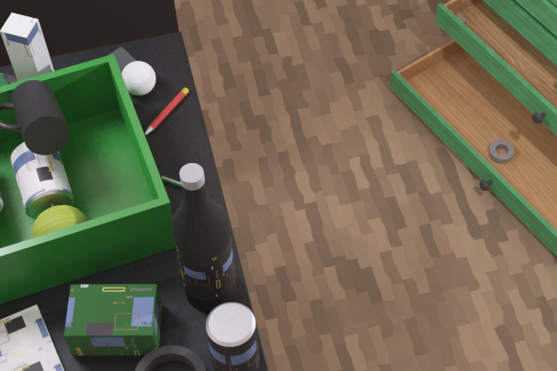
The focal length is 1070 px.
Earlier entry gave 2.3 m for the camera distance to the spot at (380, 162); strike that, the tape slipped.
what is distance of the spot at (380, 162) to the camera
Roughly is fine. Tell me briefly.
In camera coordinates, the spot at (380, 162) has a depth of 2.7 m.
